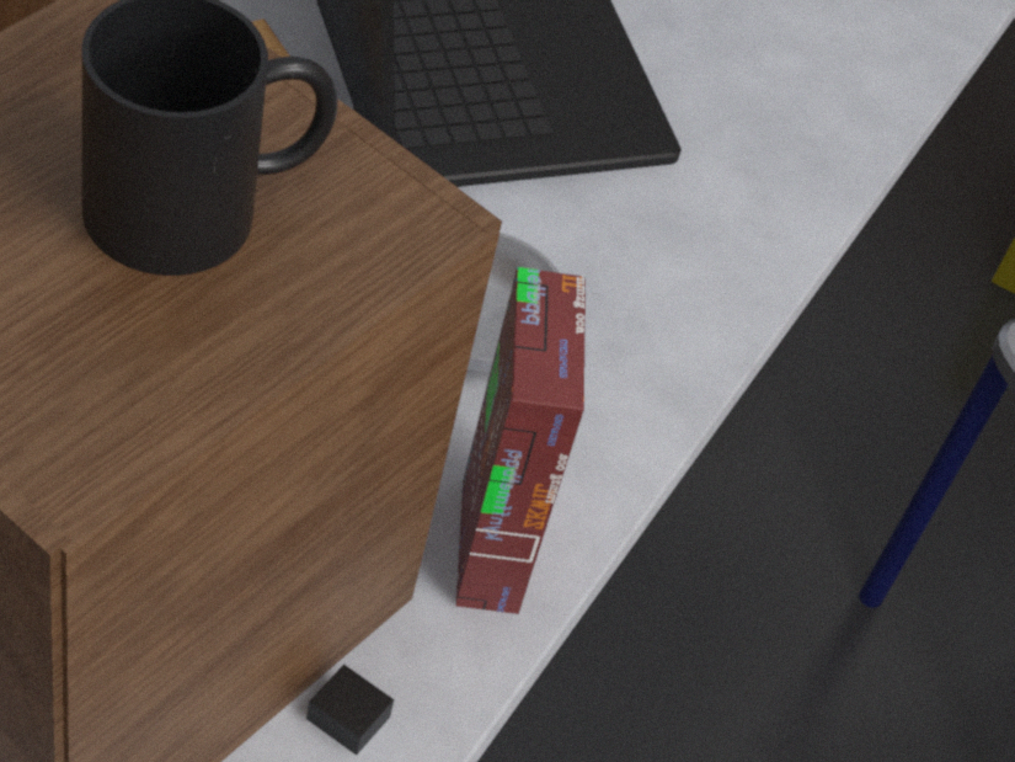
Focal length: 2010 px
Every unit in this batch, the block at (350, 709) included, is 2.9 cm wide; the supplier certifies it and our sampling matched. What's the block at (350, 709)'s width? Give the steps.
Real size = 2.9 cm (given)
No estimate is needed, so the answer is 2.9 cm.
